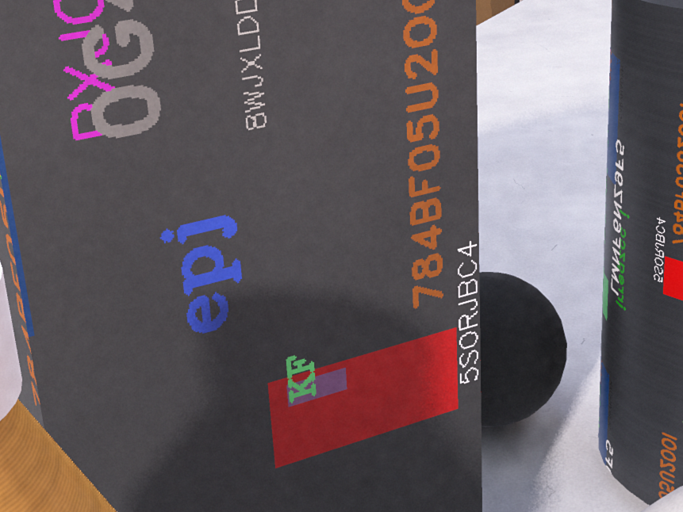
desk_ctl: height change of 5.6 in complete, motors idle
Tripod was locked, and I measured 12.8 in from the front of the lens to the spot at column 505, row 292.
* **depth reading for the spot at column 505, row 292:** 12.8 in
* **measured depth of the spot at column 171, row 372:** 8.7 in
